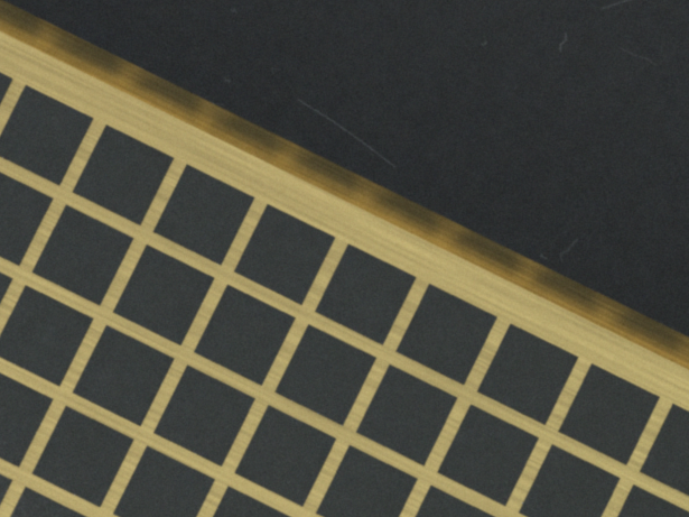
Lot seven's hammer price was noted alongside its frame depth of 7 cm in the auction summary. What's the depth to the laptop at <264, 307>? 118.6 cm.
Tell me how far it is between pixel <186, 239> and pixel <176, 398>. 3.4 cm.
